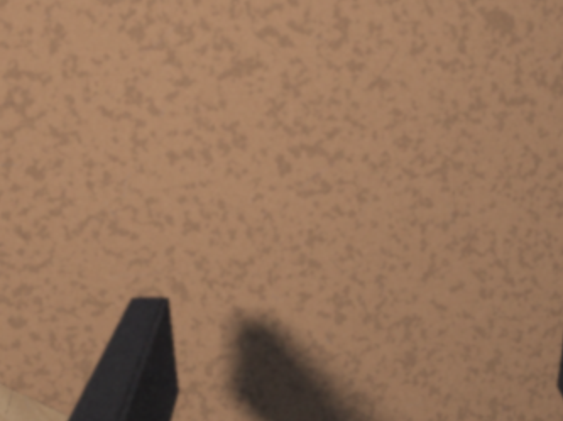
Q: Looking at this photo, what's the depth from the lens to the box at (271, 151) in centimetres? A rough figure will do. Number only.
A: 13
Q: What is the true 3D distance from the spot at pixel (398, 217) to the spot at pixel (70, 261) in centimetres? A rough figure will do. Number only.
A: 7
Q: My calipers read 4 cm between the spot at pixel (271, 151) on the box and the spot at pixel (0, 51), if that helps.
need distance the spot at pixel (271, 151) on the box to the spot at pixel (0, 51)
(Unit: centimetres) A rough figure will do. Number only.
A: 4
